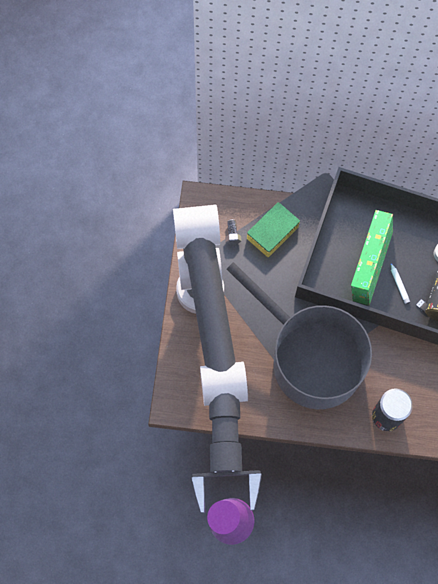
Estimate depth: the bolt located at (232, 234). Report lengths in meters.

2.3 m

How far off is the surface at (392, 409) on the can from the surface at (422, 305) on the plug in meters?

0.3 m

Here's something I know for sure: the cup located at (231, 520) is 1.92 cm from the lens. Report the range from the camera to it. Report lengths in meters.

It looks closer to 1.92 m, so I'd double-check that 1.92 cm.

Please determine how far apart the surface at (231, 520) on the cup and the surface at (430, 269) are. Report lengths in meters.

0.76 m

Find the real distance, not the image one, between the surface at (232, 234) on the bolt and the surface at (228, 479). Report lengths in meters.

0.89 m

